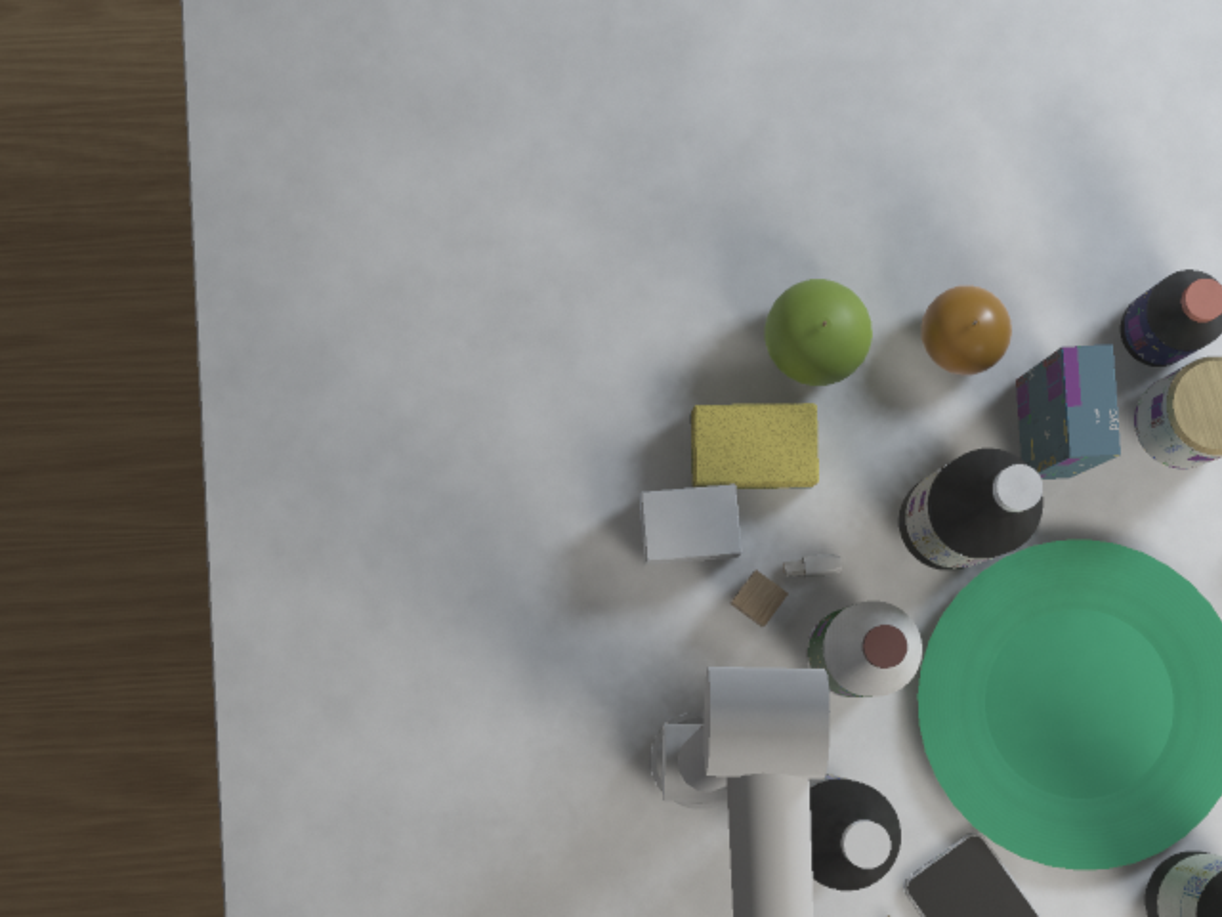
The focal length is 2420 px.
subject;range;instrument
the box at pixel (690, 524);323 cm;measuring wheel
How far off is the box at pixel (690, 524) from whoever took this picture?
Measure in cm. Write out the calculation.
Depth ~ 323.0 cm, as given
No estimate is needed, so the answer is 323.0 cm.
